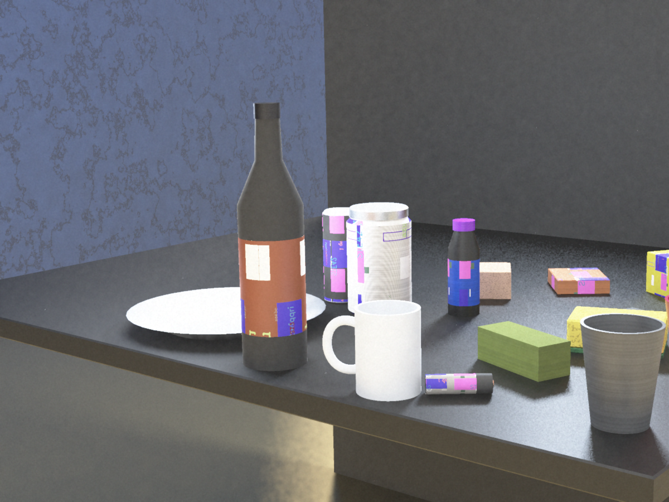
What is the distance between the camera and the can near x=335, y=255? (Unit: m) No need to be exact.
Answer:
~1.5 meters
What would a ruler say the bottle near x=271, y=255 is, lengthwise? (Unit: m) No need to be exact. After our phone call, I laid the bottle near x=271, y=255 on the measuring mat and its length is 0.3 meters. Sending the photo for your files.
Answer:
0.3 meters
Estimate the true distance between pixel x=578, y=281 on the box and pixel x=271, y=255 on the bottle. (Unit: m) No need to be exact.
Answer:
~0.6 meters
